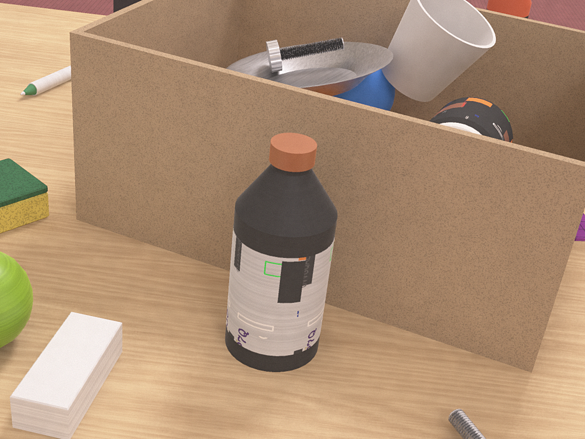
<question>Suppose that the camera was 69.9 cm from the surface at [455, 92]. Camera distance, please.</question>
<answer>69.9 cm.</answer>
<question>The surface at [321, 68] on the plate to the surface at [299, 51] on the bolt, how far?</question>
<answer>Around 2.3 cm.</answer>
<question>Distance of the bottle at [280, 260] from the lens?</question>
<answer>Around 44.6 cm.</answer>
